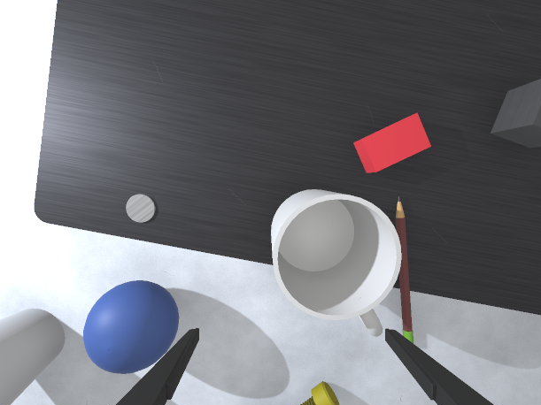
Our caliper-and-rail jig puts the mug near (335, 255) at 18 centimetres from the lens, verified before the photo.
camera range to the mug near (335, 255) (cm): 18
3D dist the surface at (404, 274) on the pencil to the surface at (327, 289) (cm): 6.3
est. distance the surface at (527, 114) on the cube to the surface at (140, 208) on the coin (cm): 23.9
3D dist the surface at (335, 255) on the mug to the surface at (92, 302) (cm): 16.9
